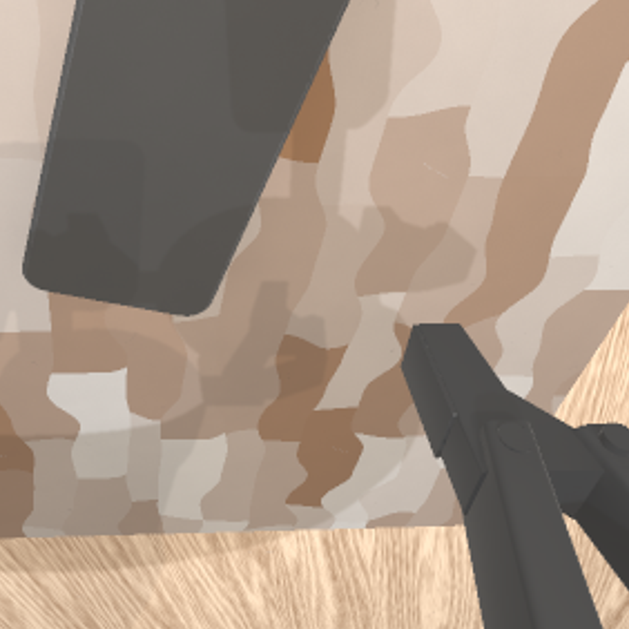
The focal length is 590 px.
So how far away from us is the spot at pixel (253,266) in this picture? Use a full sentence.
The spot at pixel (253,266) sits 21.9 cm from the camera.
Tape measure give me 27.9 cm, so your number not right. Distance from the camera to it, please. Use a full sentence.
The z-distance from the camera to the spot at pixel (253,266) is 27.9 cm.
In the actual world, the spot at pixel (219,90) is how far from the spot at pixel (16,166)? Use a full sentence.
From the spot at pixel (219,90) to the spot at pixel (16,166) it is 8.9 cm.
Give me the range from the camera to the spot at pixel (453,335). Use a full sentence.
Along the camera's viewing axis, the spot at pixel (453,335) is 14.3 cm out.
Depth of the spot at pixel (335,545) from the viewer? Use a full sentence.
The spot at pixel (335,545) sits 50.1 cm from the camera.
